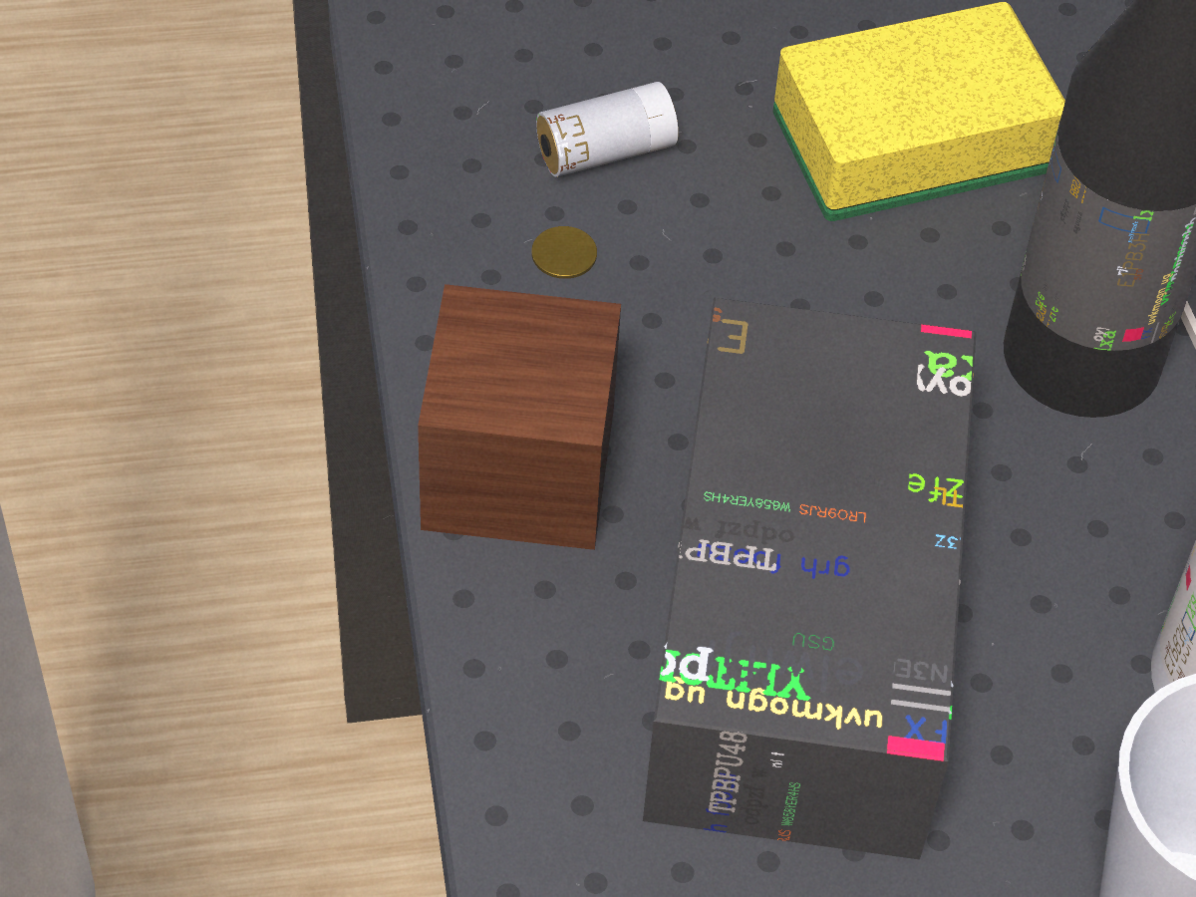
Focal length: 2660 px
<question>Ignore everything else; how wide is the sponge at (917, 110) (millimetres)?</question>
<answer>Probably around 71 mm.</answer>
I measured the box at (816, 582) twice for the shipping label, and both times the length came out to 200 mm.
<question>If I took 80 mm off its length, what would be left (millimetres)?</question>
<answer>Going by the figure you gave, it's 120 mm.</answer>
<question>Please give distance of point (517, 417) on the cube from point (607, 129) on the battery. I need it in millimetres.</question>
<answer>I get 193 mm.</answer>
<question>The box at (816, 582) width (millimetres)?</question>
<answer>99 mm wide.</answer>
